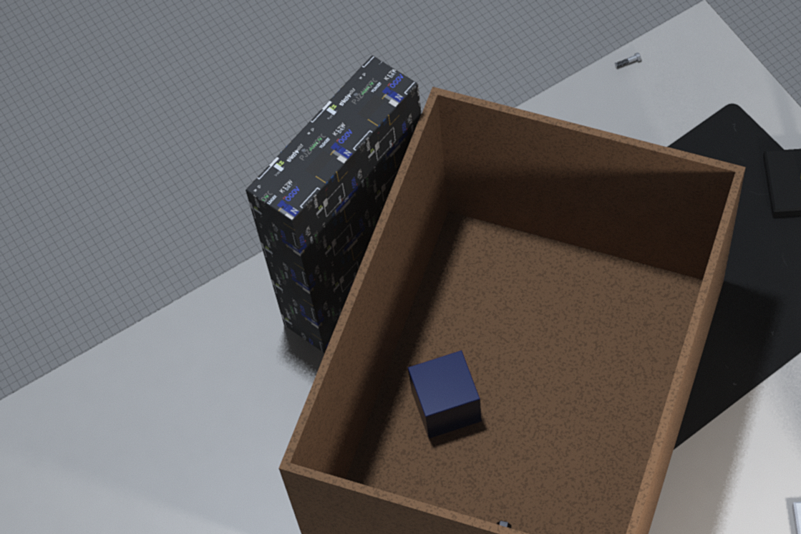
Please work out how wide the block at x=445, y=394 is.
6 centimeters.
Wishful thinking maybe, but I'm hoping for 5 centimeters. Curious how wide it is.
6 centimeters.
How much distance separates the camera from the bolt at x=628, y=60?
194 centimeters.
